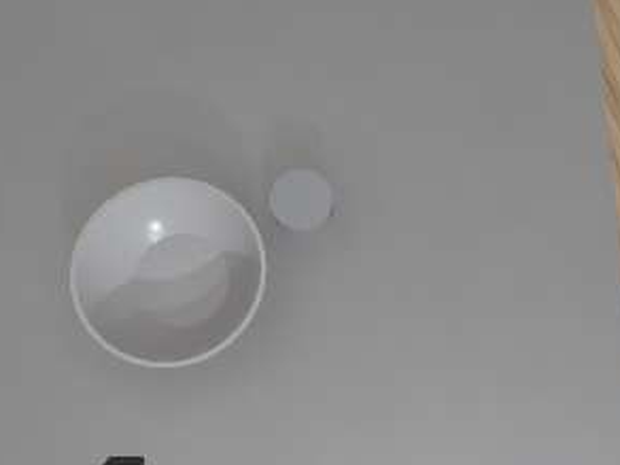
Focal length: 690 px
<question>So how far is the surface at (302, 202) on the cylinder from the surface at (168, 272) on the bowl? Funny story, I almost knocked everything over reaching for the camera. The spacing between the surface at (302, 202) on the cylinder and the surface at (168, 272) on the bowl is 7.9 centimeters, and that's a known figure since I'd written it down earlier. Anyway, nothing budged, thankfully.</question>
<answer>The straight-line distance between the surface at (302, 202) on the cylinder and the surface at (168, 272) on the bowl is 7.9 centimeters.</answer>
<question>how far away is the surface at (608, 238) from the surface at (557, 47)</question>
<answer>A string stretched from the surface at (557, 47) to the surface at (608, 238) would measure 11.4 centimeters.</answer>
